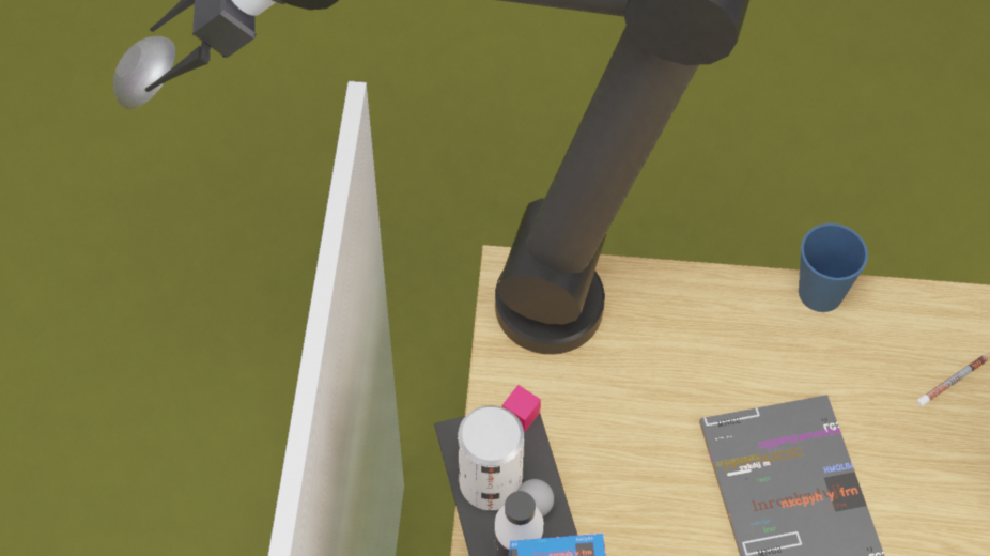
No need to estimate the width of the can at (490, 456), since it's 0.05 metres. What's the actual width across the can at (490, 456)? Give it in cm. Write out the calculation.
Physical size = 5.0 cm, as given
Answer: 5.0 cm
